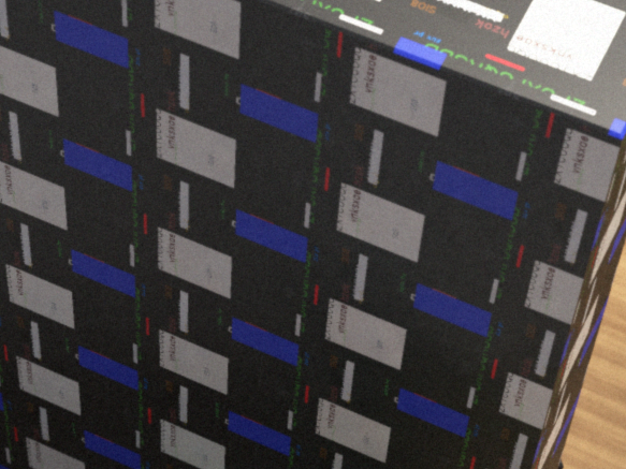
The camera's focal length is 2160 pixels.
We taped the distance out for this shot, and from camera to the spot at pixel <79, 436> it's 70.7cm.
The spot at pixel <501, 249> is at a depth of 52.8cm.
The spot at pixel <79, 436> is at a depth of 70.7cm.
